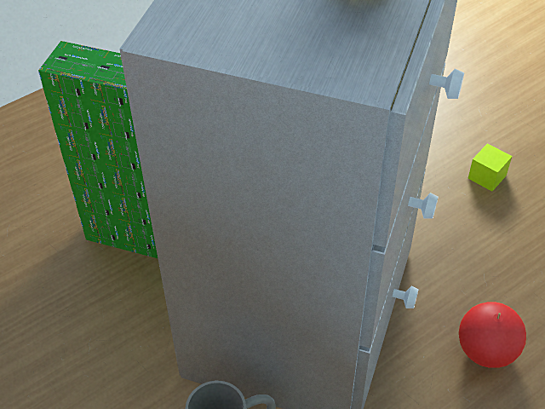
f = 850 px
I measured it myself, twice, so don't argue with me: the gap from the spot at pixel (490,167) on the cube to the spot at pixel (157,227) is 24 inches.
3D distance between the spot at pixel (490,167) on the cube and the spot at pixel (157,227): 24 inches
